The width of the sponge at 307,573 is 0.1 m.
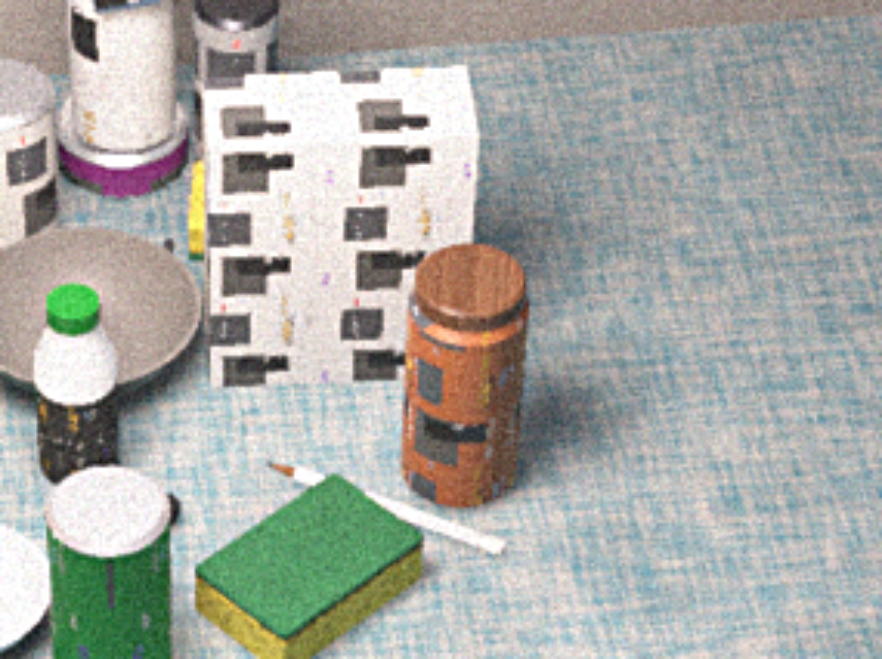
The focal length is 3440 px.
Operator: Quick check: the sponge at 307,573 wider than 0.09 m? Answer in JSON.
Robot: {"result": true}
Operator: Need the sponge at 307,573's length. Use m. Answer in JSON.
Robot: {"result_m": 0.15}
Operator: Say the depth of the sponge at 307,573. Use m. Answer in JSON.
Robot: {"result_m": 2.42}
